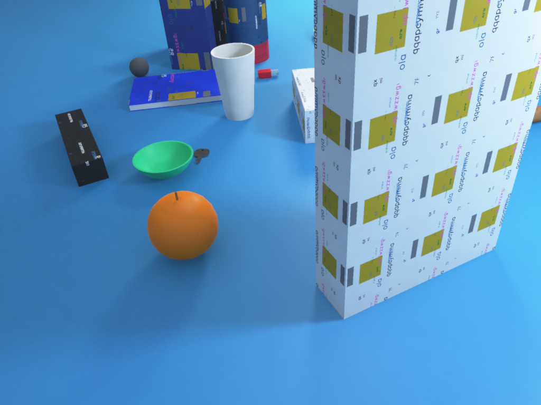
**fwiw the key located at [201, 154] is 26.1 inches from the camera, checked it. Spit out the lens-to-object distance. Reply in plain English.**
26.1 inches, as you mentioned.

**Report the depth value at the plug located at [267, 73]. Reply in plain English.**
33.7 inches.

